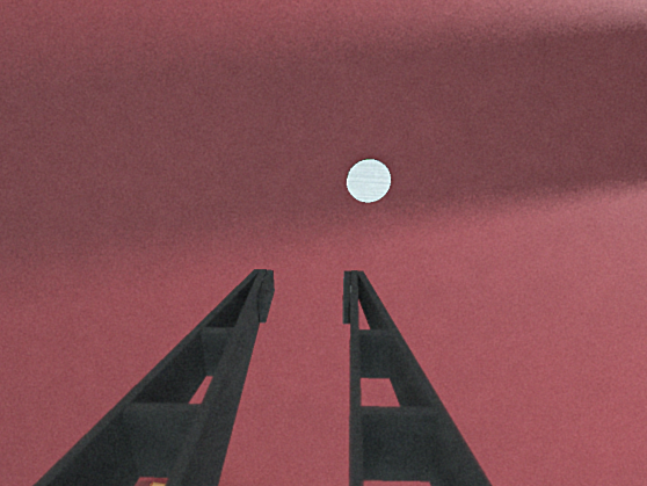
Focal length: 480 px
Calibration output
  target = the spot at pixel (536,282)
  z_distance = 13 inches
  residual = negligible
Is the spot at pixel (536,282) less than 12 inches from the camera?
No
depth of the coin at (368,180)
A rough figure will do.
Roughly 11 inches
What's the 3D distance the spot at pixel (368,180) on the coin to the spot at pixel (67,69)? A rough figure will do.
Roughly 7 inches
